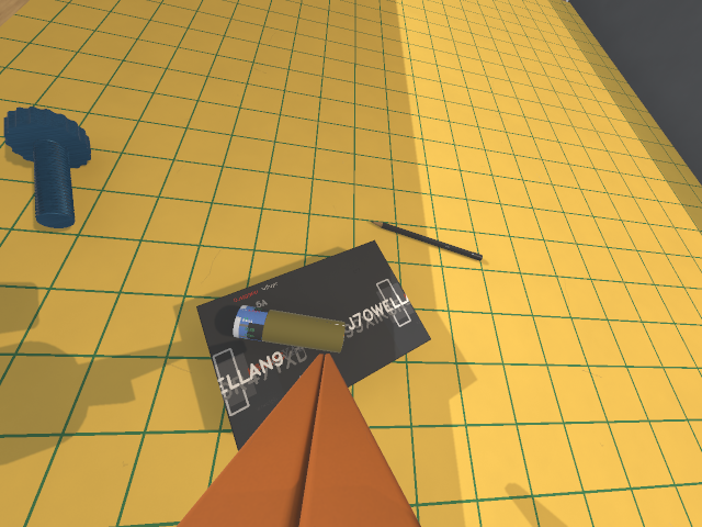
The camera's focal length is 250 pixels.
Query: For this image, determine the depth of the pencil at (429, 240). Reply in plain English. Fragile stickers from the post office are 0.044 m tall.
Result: The pencil at (429, 240) sits 0.268 m from the camera.
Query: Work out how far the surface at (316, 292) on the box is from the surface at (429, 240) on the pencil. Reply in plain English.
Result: The surface at (316, 292) on the box and the surface at (429, 240) on the pencil are 0.143 m apart.
